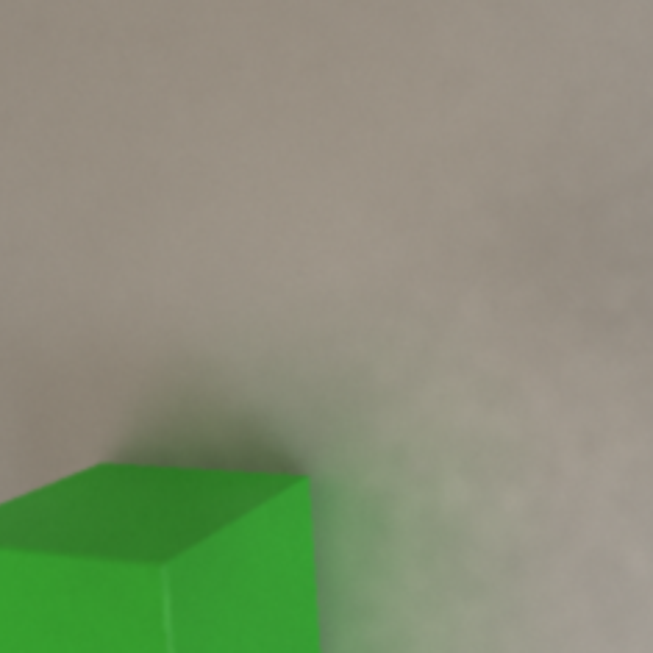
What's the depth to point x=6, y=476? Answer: 21.2cm
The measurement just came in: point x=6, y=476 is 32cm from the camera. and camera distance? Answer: 32cm
